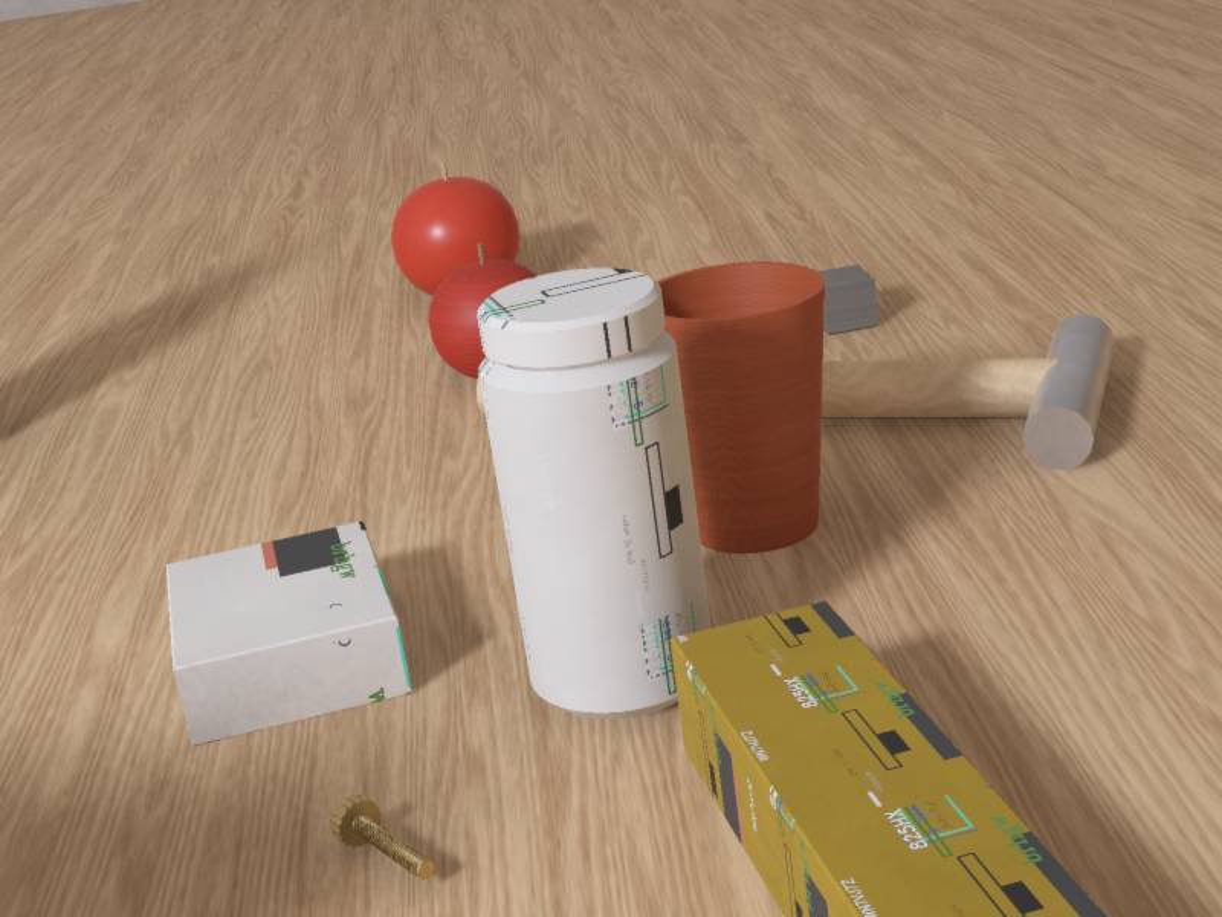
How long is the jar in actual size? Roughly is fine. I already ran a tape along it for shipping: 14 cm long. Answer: 14 cm
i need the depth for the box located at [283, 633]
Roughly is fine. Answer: roughly 58 cm
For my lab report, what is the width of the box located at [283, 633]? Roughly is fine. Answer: roughly 7 cm
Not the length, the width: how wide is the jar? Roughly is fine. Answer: roughly 6 cm
